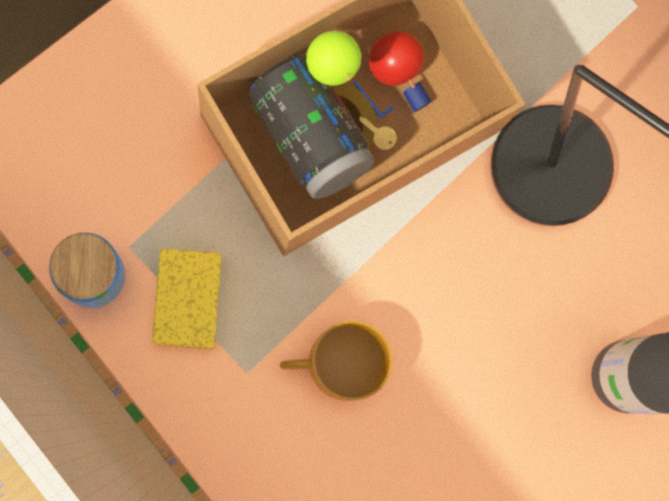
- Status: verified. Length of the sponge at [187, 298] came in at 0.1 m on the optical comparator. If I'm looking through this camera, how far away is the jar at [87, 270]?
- 1.4 m
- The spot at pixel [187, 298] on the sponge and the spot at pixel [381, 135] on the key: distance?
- 0.3 m
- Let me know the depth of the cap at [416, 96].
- 1.5 m
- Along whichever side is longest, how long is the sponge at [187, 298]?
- 0.1 m
